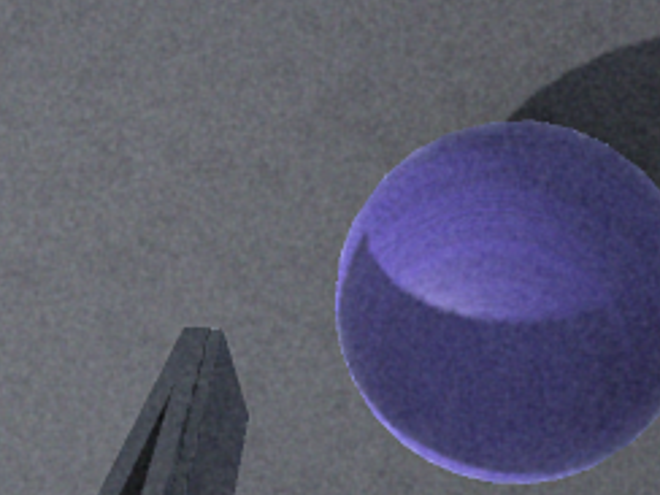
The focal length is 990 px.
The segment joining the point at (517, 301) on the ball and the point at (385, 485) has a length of 8.8cm.
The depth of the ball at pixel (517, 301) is 11.7cm.
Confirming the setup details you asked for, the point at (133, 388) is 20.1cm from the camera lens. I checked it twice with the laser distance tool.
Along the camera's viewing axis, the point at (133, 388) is 20.1cm out.
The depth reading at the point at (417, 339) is 12.2cm.
